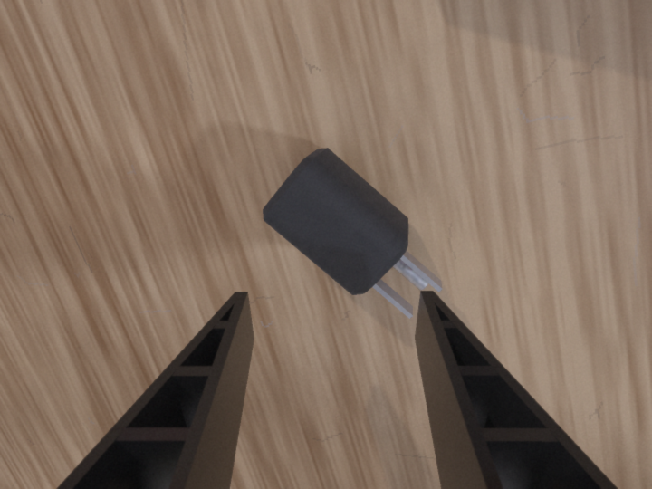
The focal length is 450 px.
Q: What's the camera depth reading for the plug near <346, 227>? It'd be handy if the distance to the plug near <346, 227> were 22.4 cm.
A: about 12.6 cm
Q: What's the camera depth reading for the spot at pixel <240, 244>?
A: about 17 cm
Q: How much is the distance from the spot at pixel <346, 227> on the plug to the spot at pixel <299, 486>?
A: about 14.1 cm
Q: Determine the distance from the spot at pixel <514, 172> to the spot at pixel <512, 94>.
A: about 2.4 cm
